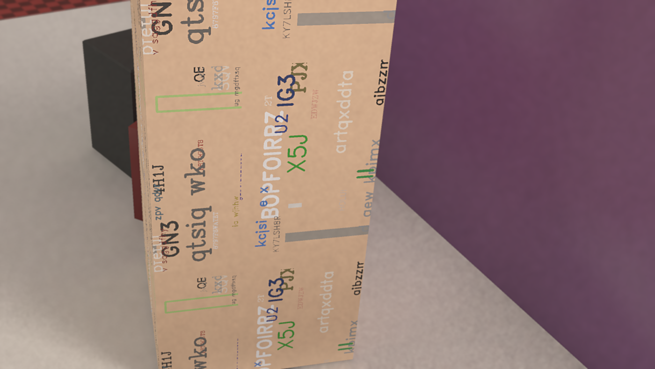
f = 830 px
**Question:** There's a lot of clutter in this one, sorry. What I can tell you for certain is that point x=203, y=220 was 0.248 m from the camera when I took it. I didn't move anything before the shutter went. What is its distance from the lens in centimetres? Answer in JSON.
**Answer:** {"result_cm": 24.8}

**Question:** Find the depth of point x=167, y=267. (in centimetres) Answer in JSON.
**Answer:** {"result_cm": 25.4}

